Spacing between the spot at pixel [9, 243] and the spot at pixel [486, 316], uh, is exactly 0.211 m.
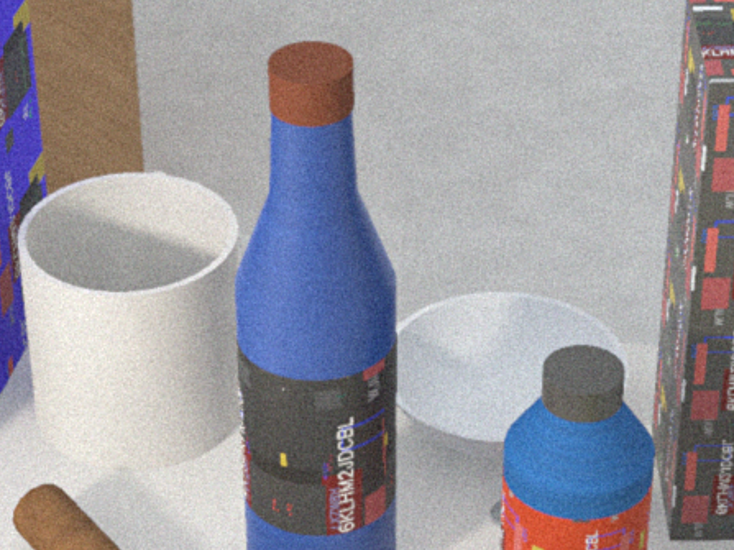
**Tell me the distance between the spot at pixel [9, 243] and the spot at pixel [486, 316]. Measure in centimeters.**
The distance from the spot at pixel [9, 243] to the spot at pixel [486, 316] is 21.1 centimetres.

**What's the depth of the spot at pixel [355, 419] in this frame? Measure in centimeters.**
Measured from the camera, the spot at pixel [355, 419] is 91.9 centimetres away.

